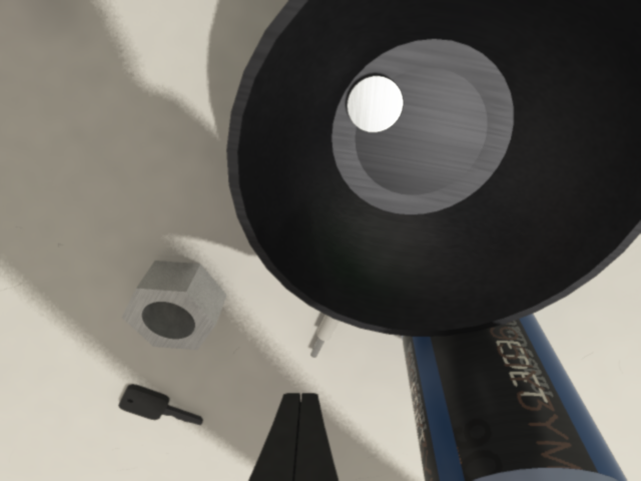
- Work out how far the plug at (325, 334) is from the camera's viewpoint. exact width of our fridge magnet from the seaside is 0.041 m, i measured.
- 0.196 m
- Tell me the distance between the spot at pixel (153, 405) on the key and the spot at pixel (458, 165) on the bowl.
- 0.234 m
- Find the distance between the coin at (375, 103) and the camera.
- 0.132 m
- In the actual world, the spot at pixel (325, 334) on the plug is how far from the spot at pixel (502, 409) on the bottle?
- 0.093 m
